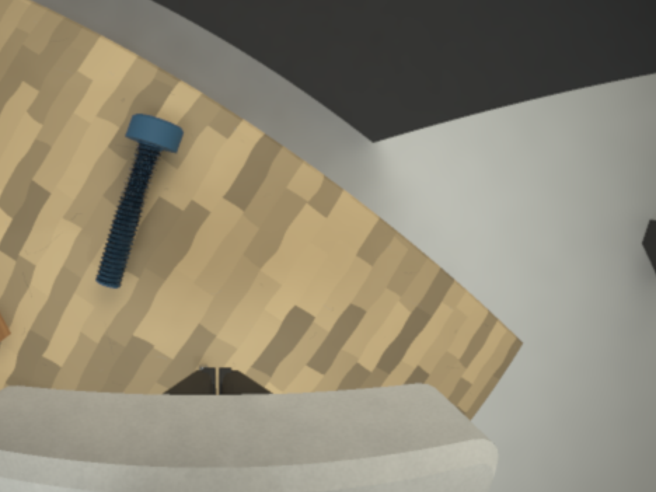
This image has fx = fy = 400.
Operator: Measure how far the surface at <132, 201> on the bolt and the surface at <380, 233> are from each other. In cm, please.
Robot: Around 15.1 cm, point to point.
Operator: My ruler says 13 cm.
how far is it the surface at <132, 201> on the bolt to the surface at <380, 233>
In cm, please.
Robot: It comes to 13 cm.
